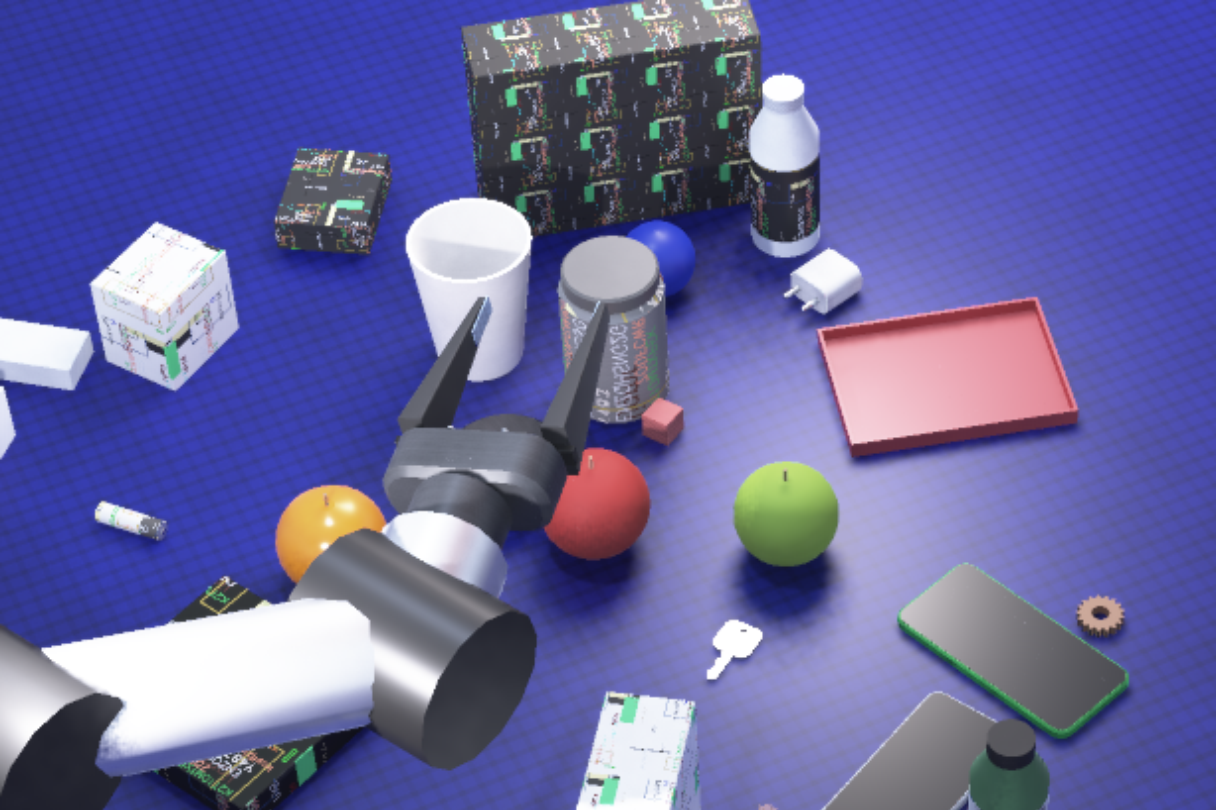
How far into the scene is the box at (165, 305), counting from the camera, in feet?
8 ft.
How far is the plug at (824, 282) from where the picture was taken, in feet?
8.3 ft.
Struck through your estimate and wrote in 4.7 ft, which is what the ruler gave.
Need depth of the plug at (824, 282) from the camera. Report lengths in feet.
4.7 ft.
